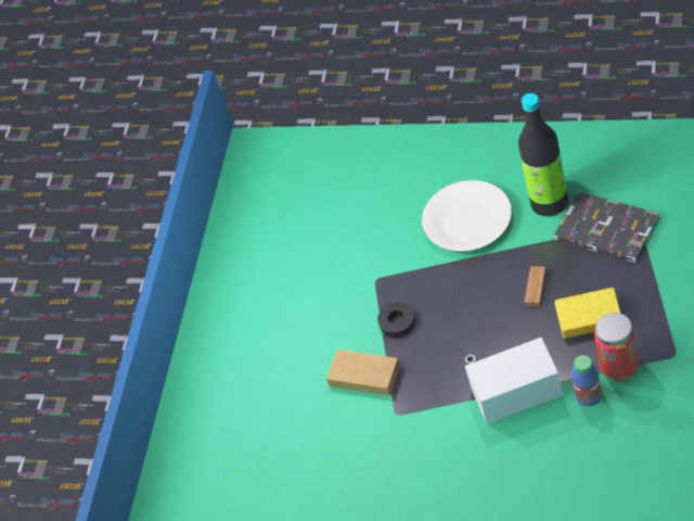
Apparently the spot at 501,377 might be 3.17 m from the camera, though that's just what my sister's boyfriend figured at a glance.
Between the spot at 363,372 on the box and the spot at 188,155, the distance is 0.6 m.
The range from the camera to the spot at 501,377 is 3.14 m.
